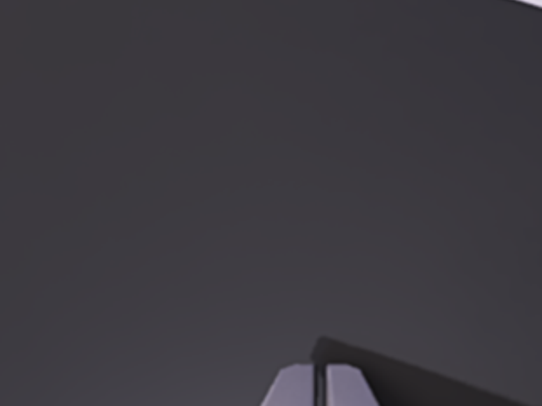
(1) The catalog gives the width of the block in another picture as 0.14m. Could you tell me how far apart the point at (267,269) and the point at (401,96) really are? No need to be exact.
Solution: approx. 0.05m
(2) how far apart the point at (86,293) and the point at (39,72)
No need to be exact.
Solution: approx. 0.07m
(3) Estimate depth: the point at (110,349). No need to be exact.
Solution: approx. 0.16m
